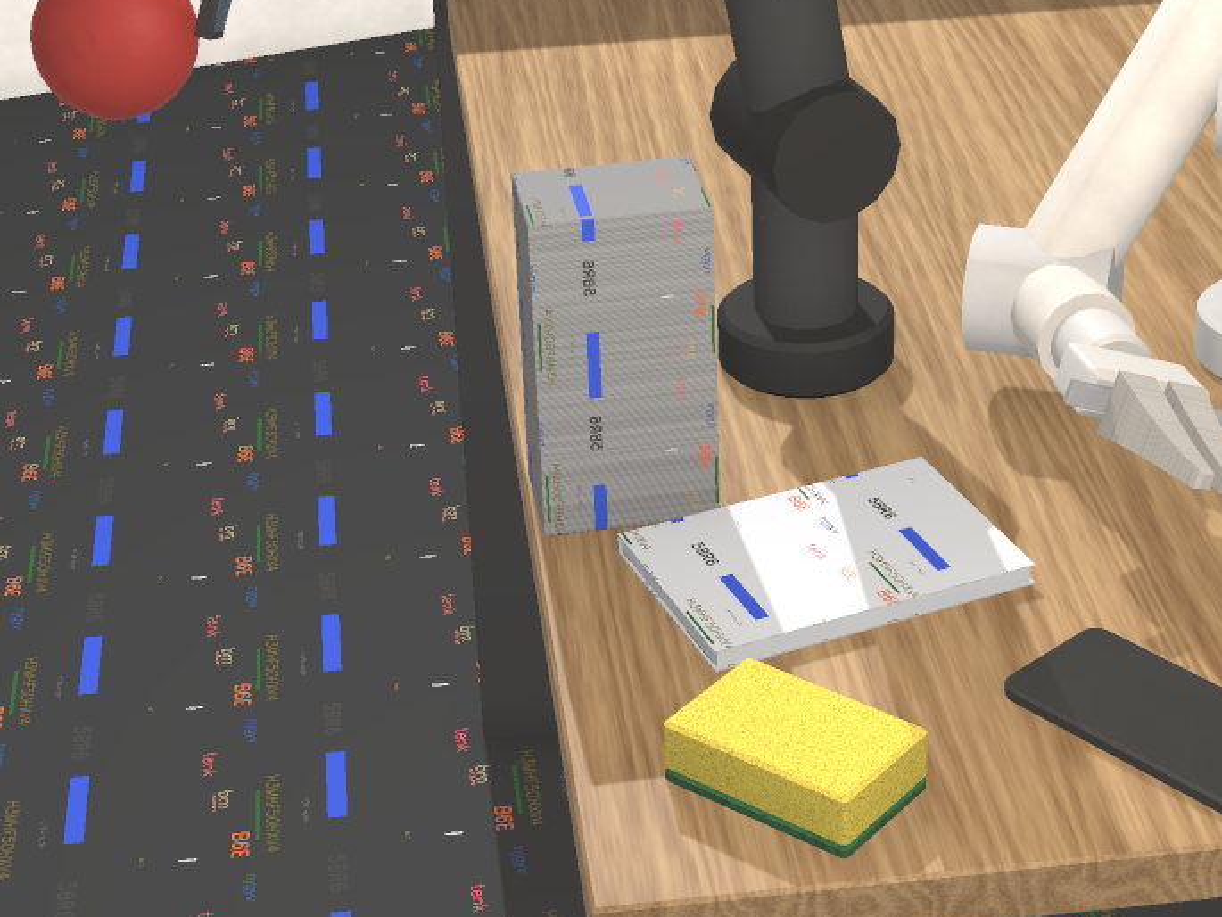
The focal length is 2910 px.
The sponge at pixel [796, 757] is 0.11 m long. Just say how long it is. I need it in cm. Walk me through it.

Actual span: about 11.0 cm (from the question)
No estimate is needed, so the answer is 11.0 cm.
